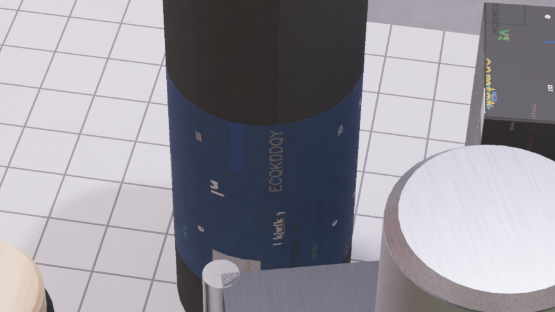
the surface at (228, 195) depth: 714mm
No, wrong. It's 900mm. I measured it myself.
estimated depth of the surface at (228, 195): 900mm
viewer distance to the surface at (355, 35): 846mm
